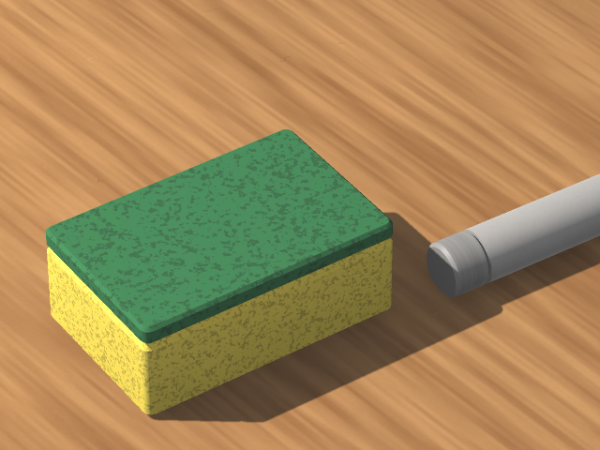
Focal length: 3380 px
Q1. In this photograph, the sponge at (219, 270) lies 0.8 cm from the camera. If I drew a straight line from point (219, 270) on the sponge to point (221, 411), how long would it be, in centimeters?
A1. Approx. 4.1 cm.

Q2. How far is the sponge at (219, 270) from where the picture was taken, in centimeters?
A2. 0.8 cm can't be right. It looks like about 96.1 cm.

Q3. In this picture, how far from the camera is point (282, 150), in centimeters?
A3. Approx. 100.4 cm.

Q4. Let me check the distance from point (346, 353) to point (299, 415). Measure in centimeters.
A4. Approx. 3 cm.

